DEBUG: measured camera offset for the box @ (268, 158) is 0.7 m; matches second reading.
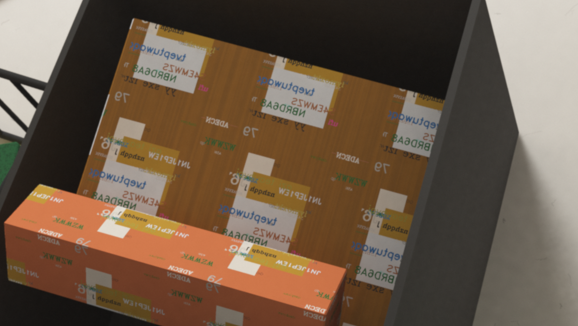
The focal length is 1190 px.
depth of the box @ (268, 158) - 0.7 m
